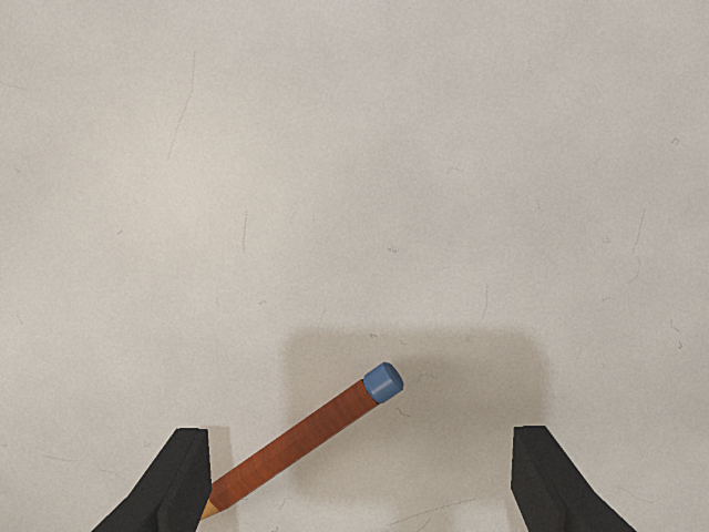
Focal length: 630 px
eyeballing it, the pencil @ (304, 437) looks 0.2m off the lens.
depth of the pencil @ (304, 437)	0.178m
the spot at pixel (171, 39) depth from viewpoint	0.158m
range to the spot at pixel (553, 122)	0.164m
